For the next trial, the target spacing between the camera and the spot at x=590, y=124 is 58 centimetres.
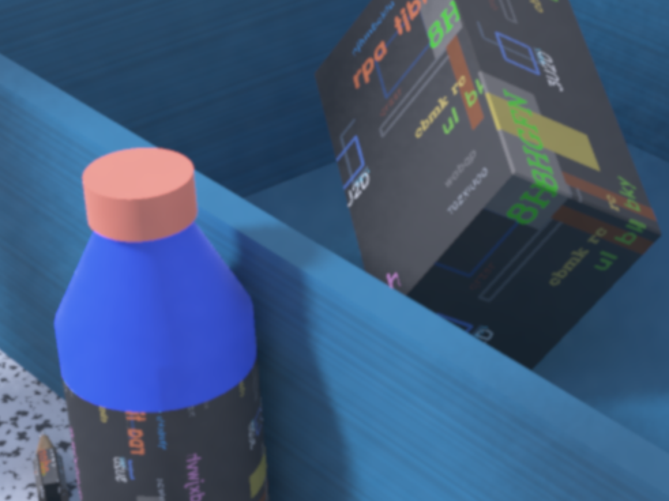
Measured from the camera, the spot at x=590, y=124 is 70 centimetres away.
